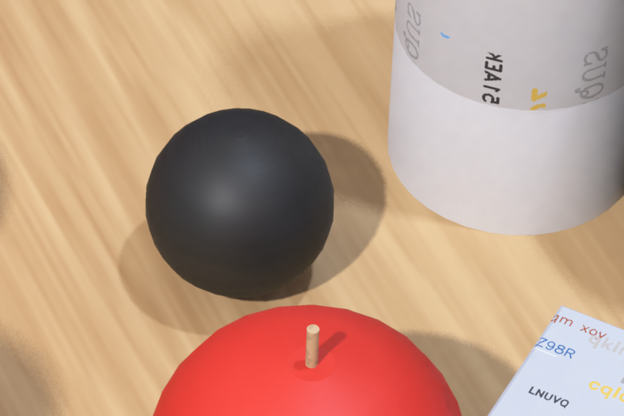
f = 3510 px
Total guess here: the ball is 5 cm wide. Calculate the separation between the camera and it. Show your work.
Physical size ≈ 4.2 cm
Endpoints: (146, 203), (333, 203)
Apparent size = 333 - 146 = 187 px
Distance from the camera = focal length * physical size / apparent size = 3510 * 4.2 / 187 = 78.8 cm
